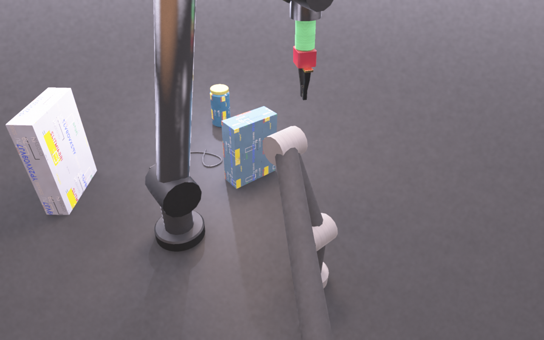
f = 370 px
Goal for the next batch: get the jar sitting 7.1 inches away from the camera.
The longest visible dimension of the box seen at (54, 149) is 11.5 inches.
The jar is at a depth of 53.4 inches.
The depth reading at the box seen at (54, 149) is 36.9 inches.
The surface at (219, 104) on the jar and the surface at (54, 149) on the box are 23 inches apart.
